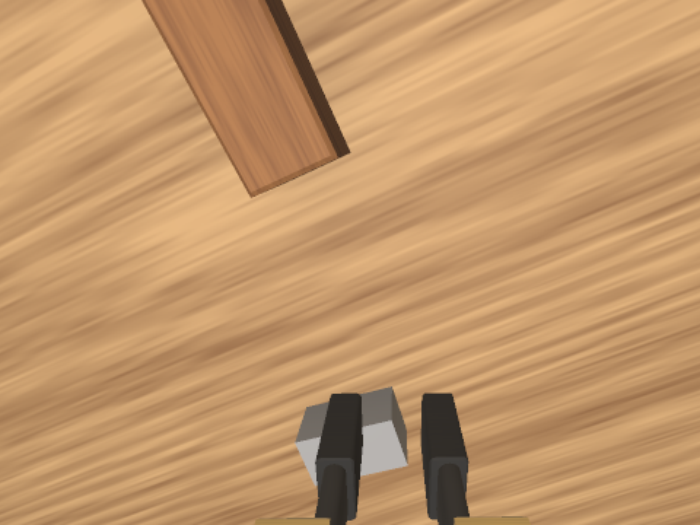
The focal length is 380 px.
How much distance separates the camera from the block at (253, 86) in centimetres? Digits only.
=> 10.7
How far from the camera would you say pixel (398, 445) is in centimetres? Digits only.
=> 15.8
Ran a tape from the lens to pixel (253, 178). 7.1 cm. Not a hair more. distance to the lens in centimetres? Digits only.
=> 7.1
